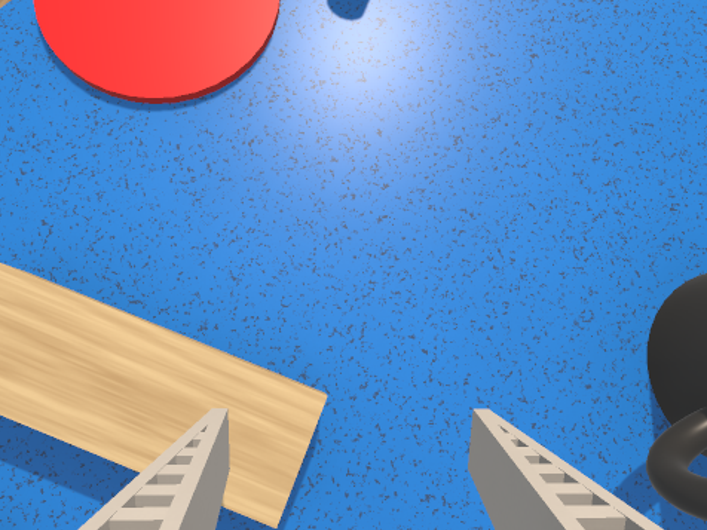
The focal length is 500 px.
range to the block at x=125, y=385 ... 14.2 cm
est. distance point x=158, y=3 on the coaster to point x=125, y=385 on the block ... 14.1 cm
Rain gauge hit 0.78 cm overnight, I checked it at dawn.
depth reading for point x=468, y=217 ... 18.6 cm
